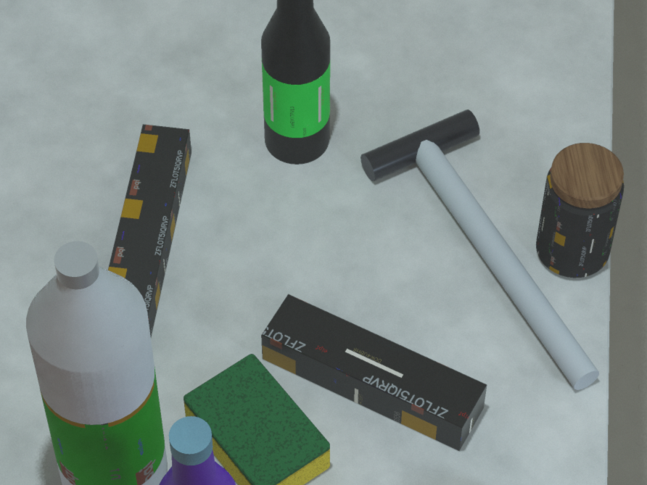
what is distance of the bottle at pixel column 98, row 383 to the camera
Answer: 141 cm
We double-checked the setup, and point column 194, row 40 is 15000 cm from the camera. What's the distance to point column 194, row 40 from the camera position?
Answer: 15000 cm can't be right. It looks like about 187 cm.
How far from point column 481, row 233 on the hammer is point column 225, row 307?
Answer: 23 cm
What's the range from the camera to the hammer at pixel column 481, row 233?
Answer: 172 cm
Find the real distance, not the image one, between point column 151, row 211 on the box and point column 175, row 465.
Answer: 38 cm
